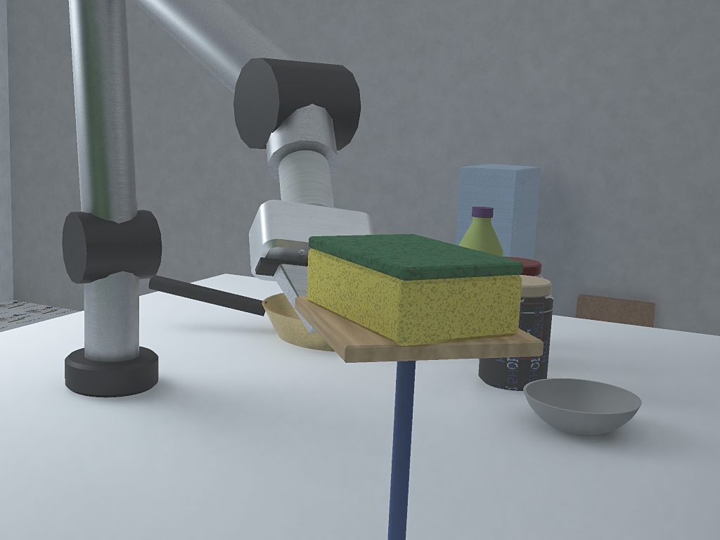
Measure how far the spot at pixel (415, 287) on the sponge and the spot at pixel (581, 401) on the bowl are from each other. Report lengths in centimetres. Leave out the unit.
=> 63.4
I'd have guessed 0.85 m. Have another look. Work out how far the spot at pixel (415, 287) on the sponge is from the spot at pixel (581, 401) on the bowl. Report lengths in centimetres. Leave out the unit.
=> 63.4
